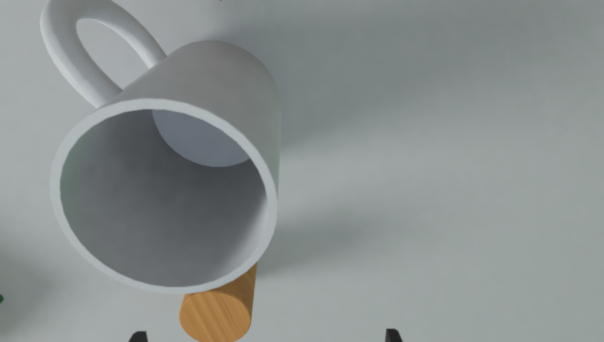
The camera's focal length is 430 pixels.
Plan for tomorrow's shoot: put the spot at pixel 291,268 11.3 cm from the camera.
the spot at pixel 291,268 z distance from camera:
27.5 cm
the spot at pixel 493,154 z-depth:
24.5 cm
